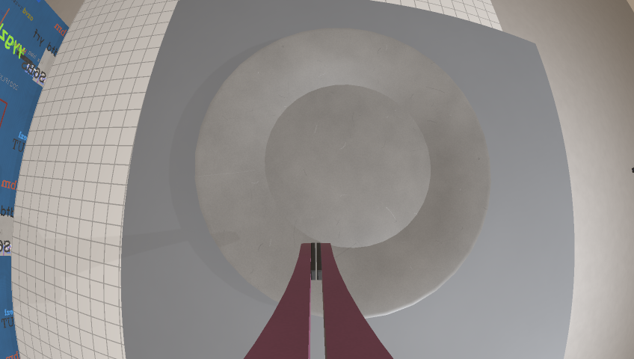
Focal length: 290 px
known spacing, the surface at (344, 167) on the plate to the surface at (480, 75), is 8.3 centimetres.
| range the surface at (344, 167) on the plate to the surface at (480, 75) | 8.3 centimetres. |
